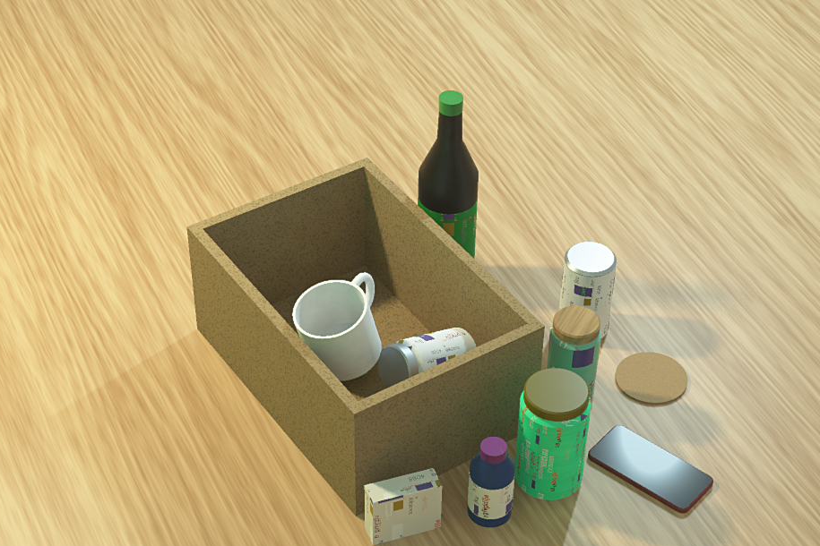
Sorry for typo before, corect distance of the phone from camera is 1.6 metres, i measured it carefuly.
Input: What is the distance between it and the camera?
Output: 1.6 metres.
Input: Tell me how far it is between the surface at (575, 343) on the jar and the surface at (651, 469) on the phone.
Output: ~0.14 metres.
